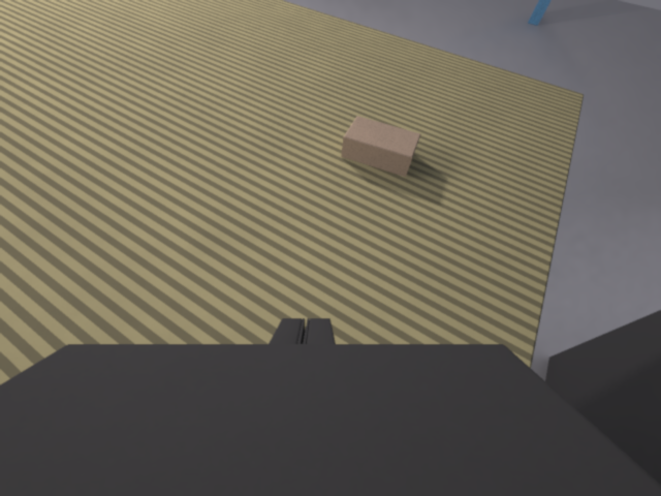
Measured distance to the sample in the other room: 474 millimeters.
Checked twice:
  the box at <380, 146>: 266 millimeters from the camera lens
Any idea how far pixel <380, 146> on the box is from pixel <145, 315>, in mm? around 223 millimeters
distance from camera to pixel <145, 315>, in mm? around 185 millimeters
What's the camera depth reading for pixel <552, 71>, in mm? around 1905 millimeters
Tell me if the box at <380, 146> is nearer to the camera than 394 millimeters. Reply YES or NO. YES
